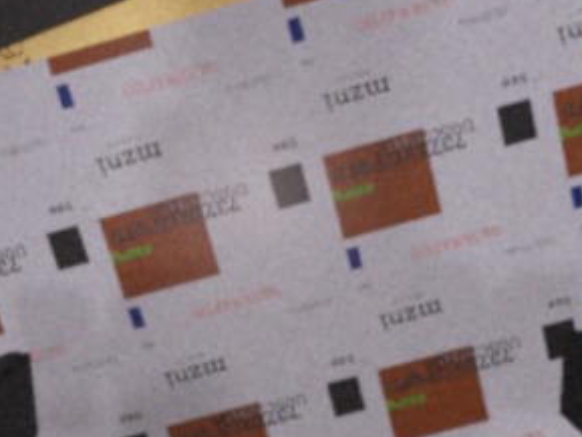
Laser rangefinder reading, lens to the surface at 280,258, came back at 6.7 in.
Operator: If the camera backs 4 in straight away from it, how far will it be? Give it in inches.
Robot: 10.7 in.
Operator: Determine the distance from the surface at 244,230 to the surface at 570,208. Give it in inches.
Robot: 3.5 in.
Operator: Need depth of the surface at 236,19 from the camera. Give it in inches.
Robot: 6.3 in.
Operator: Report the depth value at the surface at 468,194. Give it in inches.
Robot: 6.8 in.
